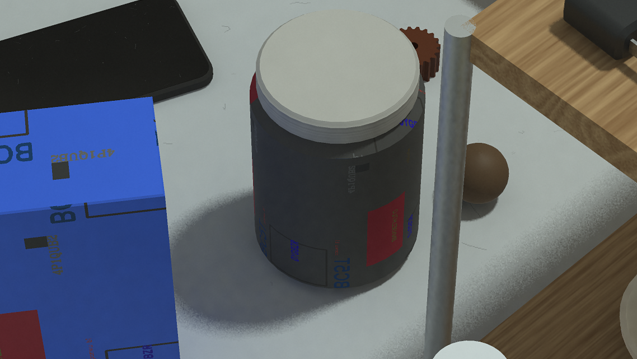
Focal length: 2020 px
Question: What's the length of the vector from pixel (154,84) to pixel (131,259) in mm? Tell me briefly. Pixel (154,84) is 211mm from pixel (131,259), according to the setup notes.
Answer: The vector from pixel (154,84) to pixel (131,259) has a length of 211mm.

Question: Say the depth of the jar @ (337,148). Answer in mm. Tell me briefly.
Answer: Along the camera's viewing axis, the jar @ (337,148) is 861mm out.

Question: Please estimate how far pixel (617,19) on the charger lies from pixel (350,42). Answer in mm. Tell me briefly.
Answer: Going straight from pixel (617,19) on the charger to pixel (350,42) covers 200mm.

